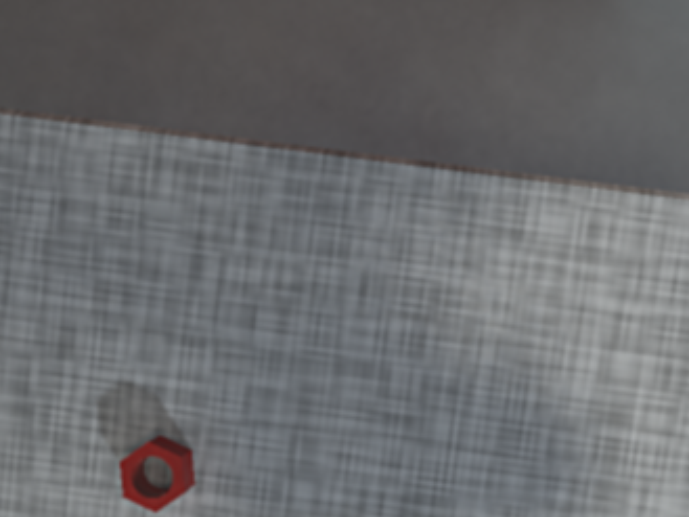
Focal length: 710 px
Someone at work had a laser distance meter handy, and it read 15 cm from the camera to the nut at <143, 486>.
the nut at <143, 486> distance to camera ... 15 cm
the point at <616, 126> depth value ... 69.6 cm
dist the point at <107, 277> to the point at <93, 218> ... 1.3 cm
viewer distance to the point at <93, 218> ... 15.7 cm
